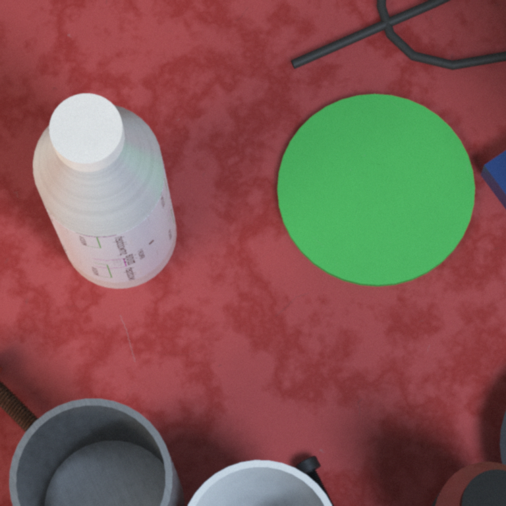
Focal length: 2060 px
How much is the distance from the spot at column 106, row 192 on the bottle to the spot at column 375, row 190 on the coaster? The vector from the spot at column 106, row 192 on the bottle to the spot at column 375, row 190 on the coaster has a length of 19.2 centimeters.
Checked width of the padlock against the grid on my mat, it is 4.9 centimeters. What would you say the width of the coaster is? The true width of the coaster is 9.8 centimeters.
